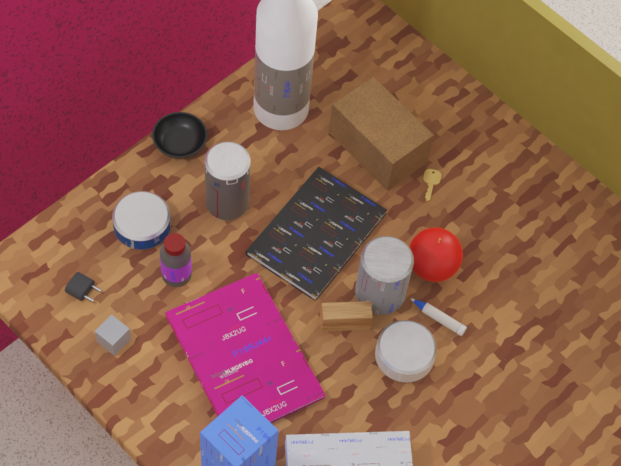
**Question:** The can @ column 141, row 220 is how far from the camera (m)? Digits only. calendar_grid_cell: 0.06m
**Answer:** 1.95

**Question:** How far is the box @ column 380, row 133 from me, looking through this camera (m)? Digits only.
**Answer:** 2

